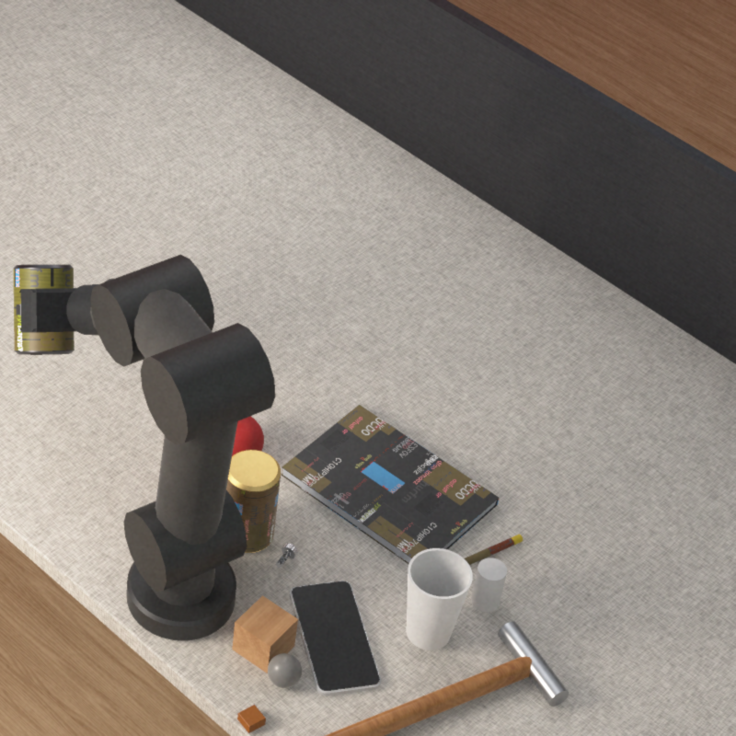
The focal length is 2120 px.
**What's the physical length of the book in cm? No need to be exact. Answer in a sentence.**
Along its longest axis, the book measures 23 cm.

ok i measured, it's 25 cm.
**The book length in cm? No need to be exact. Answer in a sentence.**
The overall length of the book works out to 25 cm.

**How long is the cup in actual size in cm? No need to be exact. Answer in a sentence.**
The longest visible dimension of the cup is 13 cm.

